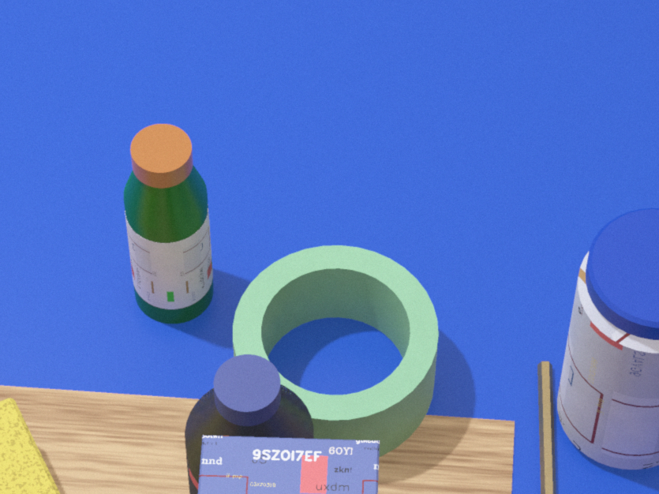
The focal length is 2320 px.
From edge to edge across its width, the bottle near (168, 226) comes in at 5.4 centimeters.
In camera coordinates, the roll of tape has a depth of 162.2 centimeters.
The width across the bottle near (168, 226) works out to 5.4 centimeters.
